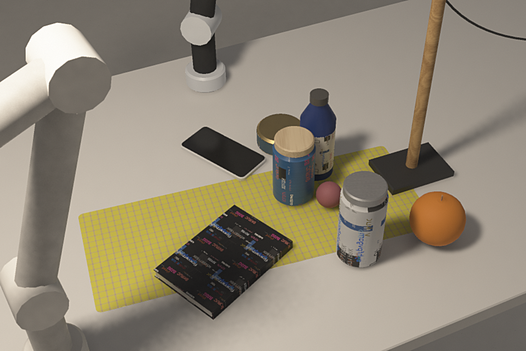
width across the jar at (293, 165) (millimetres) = 65
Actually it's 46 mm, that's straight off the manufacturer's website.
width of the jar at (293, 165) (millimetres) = 46
